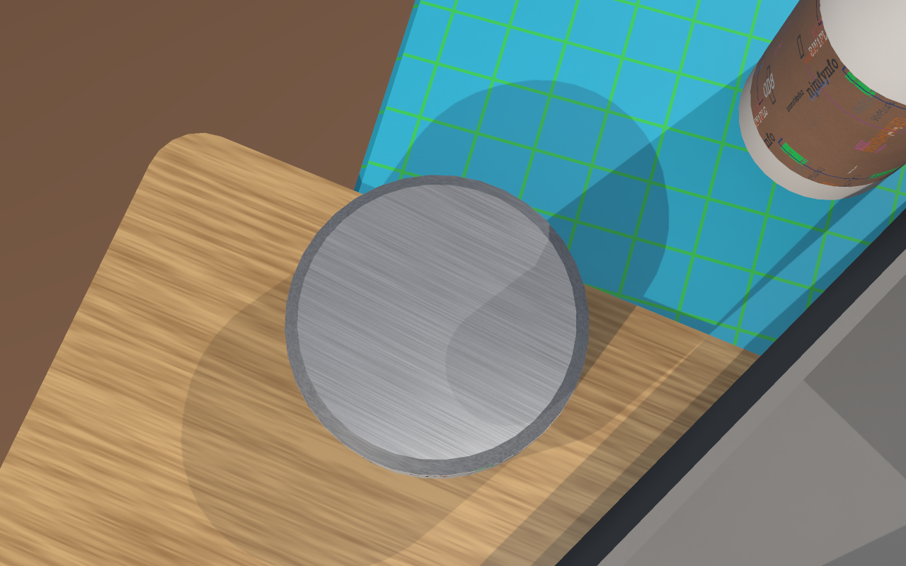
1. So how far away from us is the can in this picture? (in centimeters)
31.8 cm
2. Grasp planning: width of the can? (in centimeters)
8.4 cm
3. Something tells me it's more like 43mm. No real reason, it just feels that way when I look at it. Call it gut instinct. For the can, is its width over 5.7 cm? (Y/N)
Y
